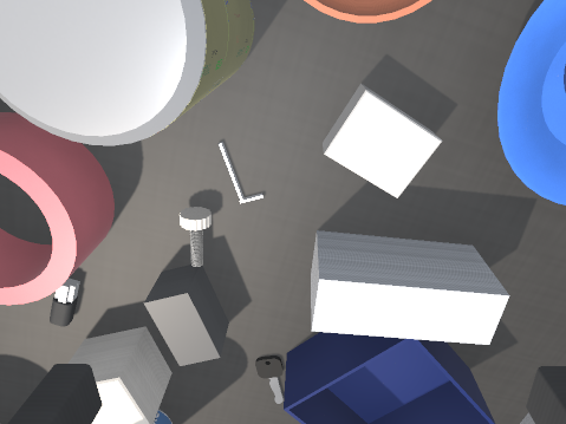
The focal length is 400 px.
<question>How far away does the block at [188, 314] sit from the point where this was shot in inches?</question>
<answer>It's roughly 10 in from the lens.</answer>
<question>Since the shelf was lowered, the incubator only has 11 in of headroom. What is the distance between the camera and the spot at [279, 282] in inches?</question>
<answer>Depth: 11 in.</answer>
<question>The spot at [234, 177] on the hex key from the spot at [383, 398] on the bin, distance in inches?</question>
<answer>I get 9 in.</answer>
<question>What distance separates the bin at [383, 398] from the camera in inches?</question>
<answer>About 13 in.</answer>
